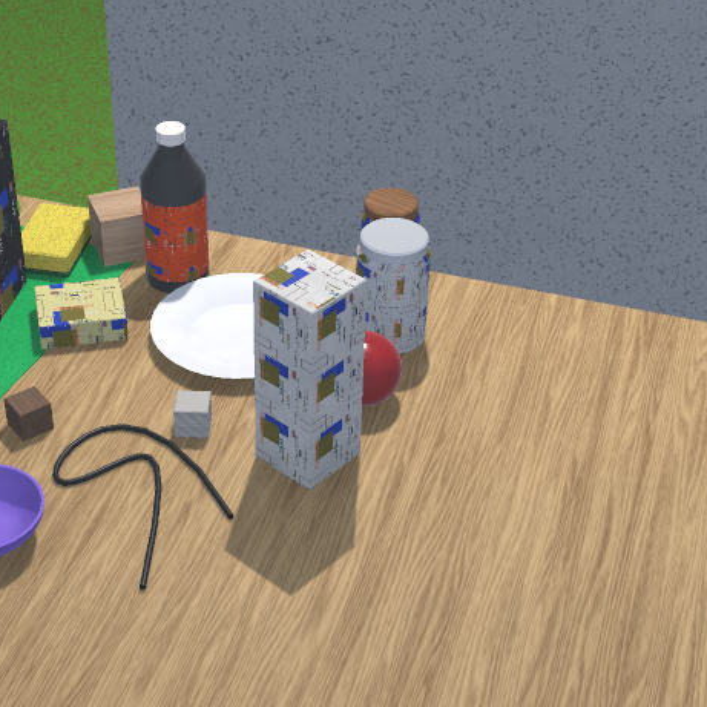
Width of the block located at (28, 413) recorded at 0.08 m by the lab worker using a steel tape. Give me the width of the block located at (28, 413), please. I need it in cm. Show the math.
Physical size ~ 8.0 cm, as given
So the width is 8.0 cm.
